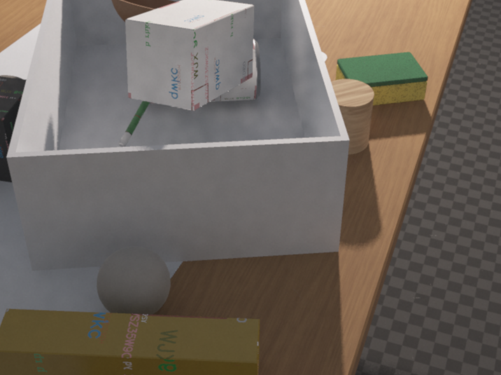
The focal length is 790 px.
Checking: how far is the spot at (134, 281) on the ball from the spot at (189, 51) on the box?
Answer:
About 0.206 meters, straight-line.
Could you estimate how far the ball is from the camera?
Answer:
0.59 meters.
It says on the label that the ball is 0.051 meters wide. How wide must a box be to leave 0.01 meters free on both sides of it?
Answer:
That comes to 0.071 meters.
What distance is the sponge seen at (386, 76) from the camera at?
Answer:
Depth: 0.8 meters.
